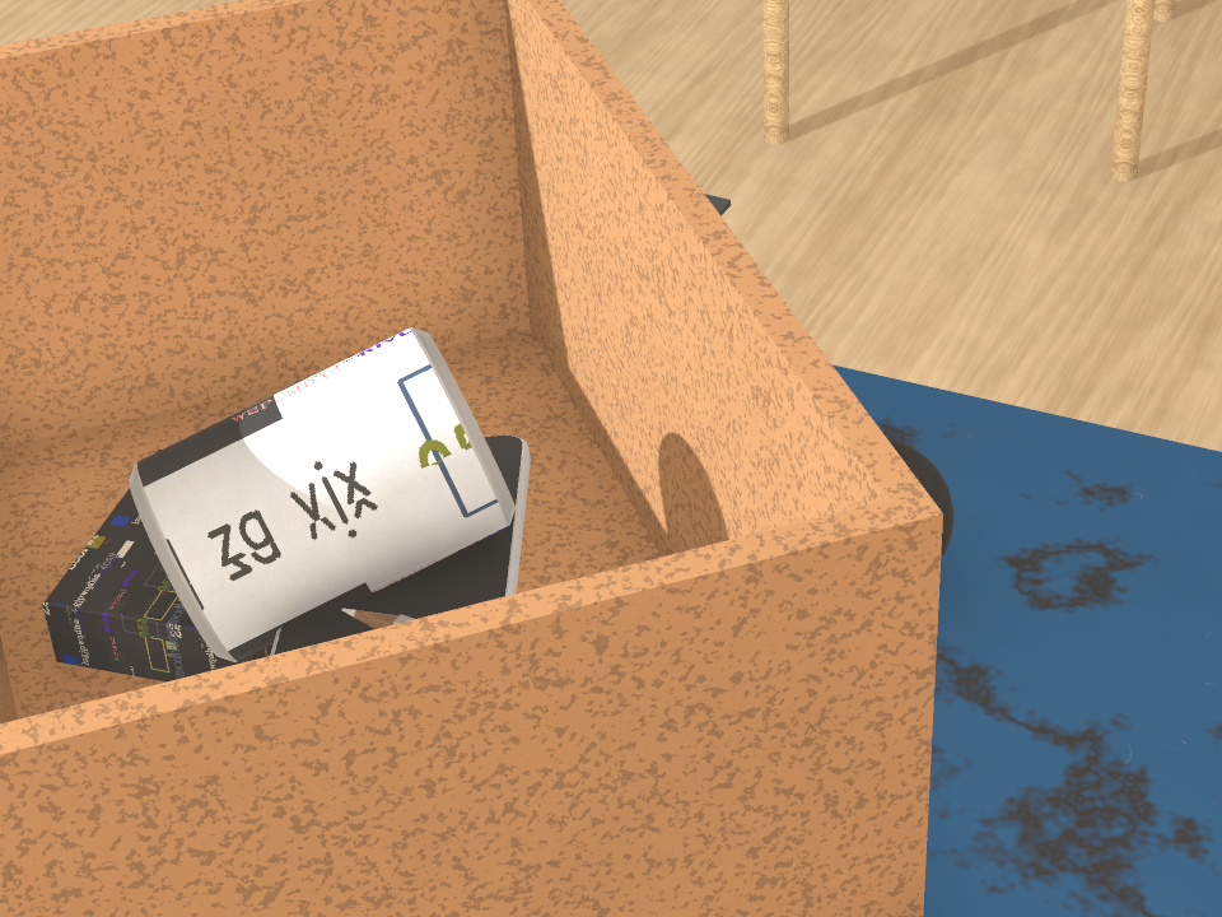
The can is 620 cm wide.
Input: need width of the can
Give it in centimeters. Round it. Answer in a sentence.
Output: That 620 cm doesn't fit this picture. I'd estimate 7 cm.
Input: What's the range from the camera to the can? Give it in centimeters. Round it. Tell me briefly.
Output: Estimated at 76 cm.
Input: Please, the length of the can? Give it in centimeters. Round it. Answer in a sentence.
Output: I'd say 11 cm.
